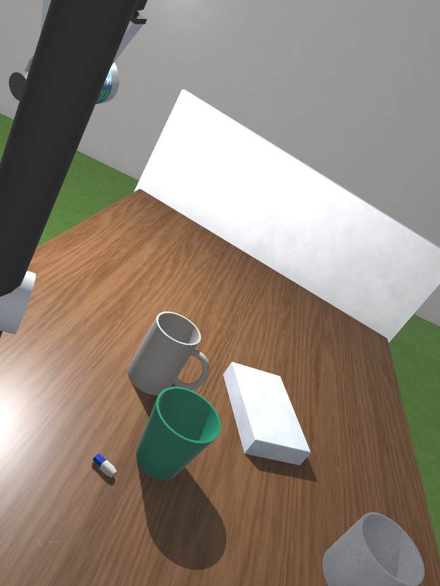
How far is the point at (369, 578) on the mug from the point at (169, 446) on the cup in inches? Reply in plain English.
Around 10.5 inches, point to point.
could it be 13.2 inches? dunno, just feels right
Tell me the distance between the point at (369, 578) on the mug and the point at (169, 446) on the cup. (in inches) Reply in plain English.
About 10.5 inches.
